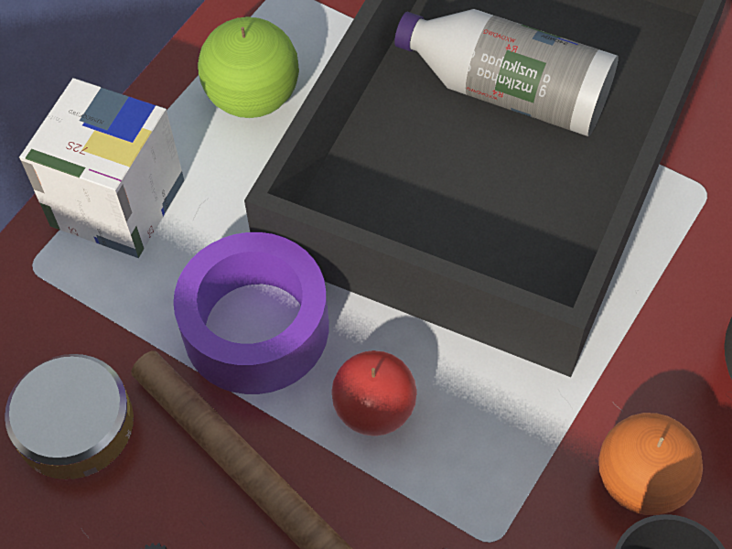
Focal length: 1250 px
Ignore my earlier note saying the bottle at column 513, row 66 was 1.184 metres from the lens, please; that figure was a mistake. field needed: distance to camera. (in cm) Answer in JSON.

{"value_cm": 98.1}

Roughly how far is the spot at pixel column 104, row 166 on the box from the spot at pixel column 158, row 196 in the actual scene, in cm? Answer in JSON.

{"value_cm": 7.5}

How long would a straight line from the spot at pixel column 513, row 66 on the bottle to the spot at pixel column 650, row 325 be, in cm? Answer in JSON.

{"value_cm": 22.8}

